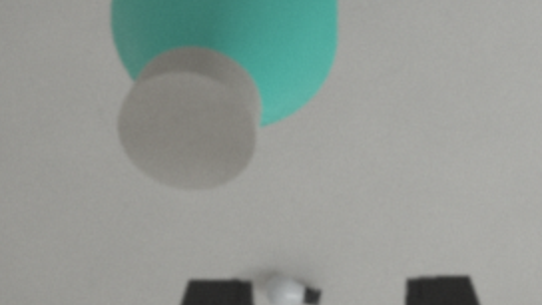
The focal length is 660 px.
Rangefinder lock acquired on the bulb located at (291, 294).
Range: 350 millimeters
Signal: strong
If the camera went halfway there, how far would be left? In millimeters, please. 175 millimeters
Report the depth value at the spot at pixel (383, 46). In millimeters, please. Approximately 284 millimeters
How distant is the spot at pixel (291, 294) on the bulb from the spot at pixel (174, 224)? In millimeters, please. Approximately 71 millimeters
